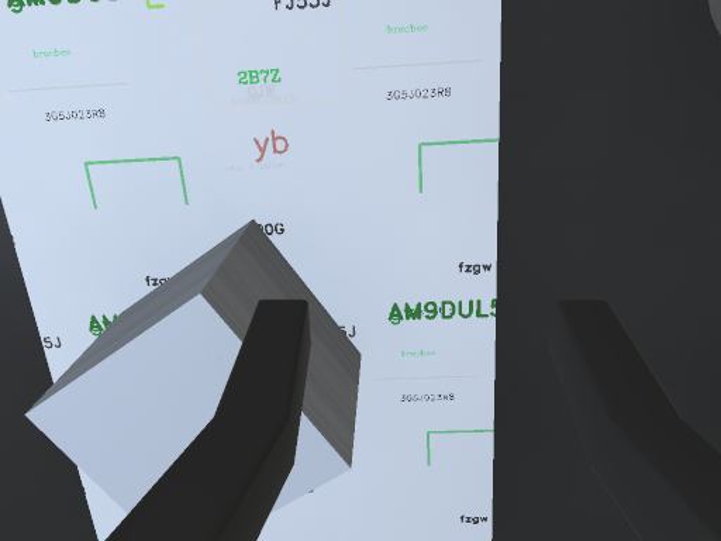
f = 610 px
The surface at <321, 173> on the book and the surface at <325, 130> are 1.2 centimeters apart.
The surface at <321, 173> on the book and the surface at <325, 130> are 1.2 centimeters apart.
